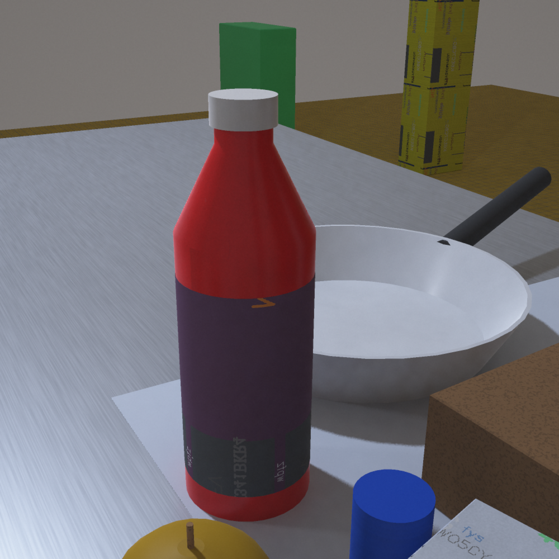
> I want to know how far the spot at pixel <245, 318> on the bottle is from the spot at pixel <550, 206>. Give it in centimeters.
Looks like 309.6 cm.
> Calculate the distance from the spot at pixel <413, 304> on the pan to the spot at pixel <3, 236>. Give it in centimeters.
~41.8 cm
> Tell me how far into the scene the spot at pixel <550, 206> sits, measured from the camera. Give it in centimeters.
The camera is 317.3 cm from the spot at pixel <550, 206>.
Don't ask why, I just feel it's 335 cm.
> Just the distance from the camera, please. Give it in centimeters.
317.3 cm or so.
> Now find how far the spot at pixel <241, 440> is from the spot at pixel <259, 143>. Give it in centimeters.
Looks like 13.7 cm.
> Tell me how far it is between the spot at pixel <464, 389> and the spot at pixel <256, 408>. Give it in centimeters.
They're about 10.4 cm apart.
